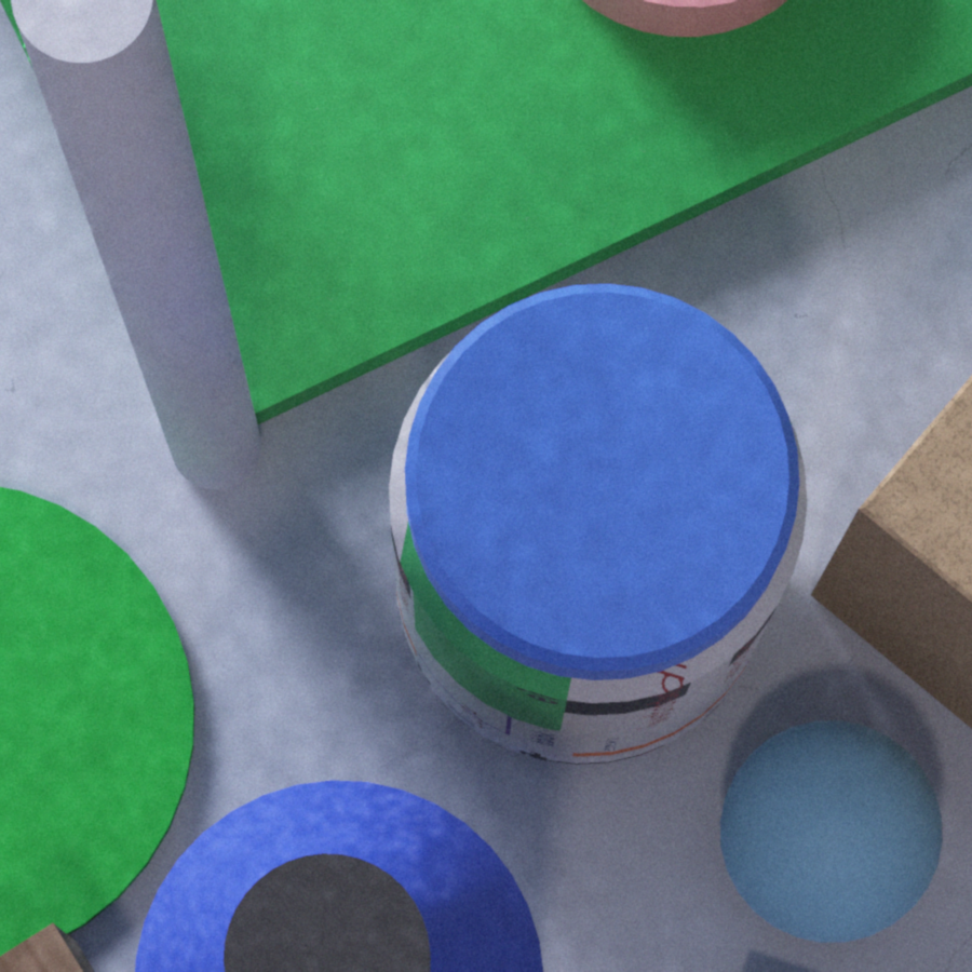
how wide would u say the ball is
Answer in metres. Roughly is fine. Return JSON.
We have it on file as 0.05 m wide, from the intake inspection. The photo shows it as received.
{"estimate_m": 0.05}
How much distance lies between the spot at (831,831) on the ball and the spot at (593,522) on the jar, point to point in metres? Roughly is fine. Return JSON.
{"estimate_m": 0.11}
